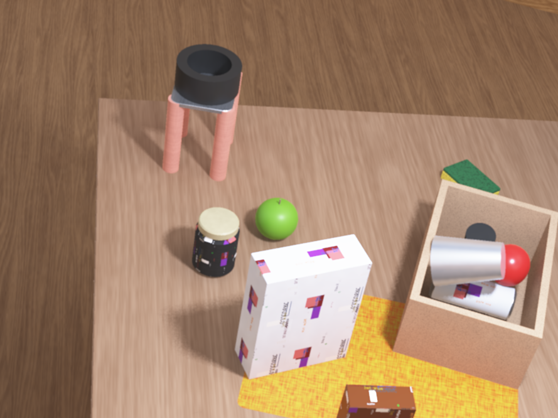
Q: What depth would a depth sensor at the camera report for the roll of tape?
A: 1.76 metres
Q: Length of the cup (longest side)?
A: 0.11 metres
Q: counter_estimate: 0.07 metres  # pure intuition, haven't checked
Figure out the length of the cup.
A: 0.11 metres
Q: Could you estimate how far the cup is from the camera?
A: 1.63 metres
